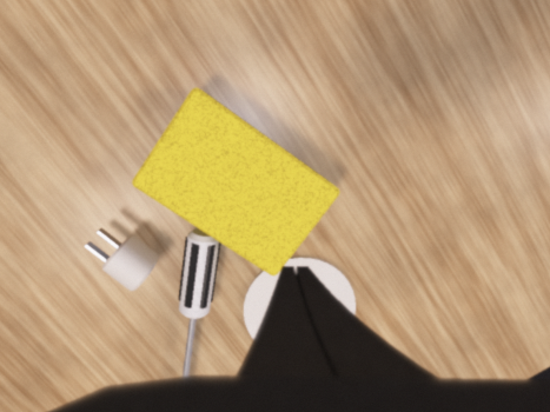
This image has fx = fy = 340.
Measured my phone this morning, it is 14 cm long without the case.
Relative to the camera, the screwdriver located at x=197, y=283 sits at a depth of 23 cm.
